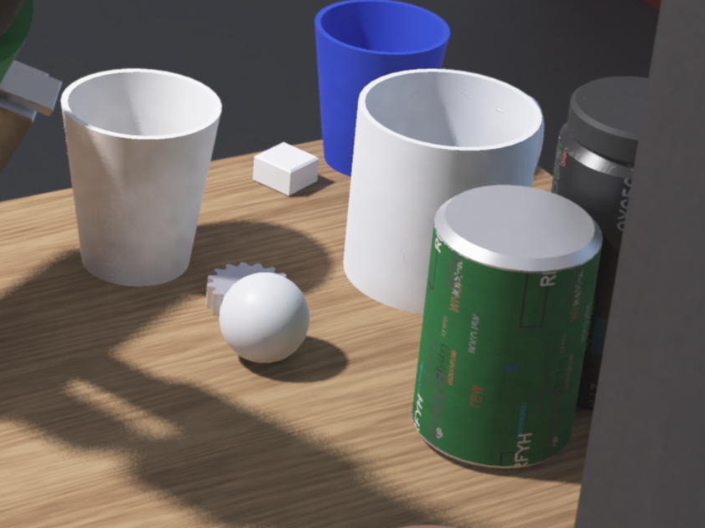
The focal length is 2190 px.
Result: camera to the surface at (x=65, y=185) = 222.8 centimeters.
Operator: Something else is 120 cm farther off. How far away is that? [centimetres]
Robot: 342.8
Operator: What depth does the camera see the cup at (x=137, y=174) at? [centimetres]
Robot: 87.8
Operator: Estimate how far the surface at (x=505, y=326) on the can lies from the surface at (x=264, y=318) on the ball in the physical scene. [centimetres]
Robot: 10.9
